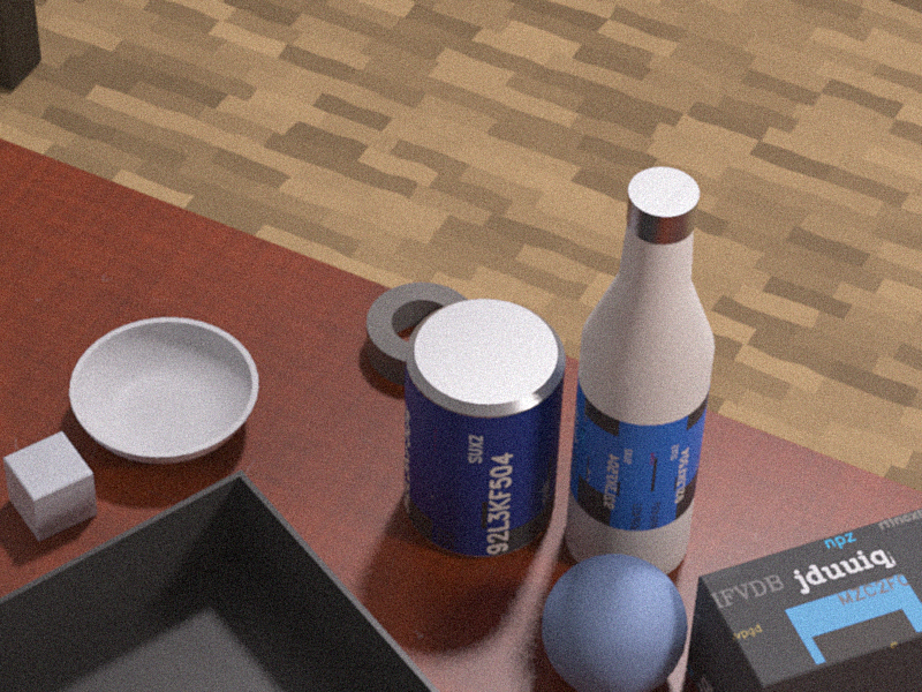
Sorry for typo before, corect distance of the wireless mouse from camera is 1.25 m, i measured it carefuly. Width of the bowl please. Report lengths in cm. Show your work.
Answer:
Depth ≈ 134.9 cm
Edge pixels: (70, 390), (257, 390)
Size in pixels = 257 - 70 = 187 px
Focal length ≈ 2720 px
Physical size = depth · size in pixels / focal length = 134.9 · 187 / 2720 = 9.3 cm
